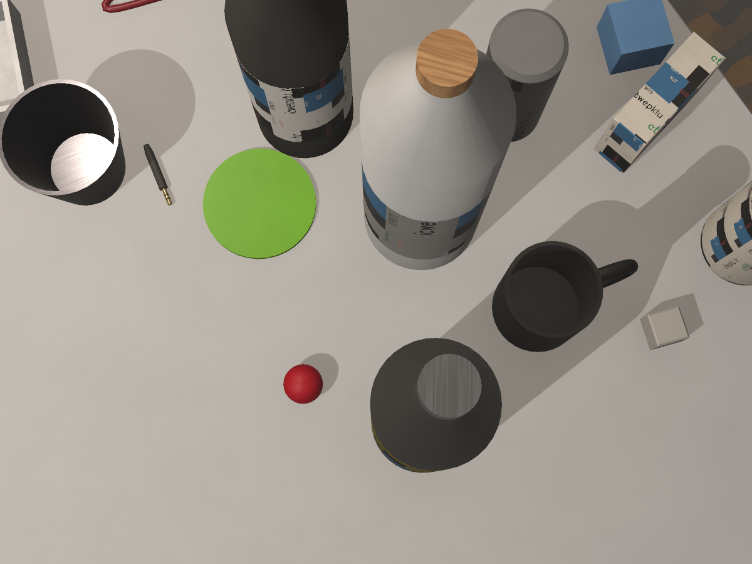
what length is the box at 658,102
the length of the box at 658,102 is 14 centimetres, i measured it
14 centimetres
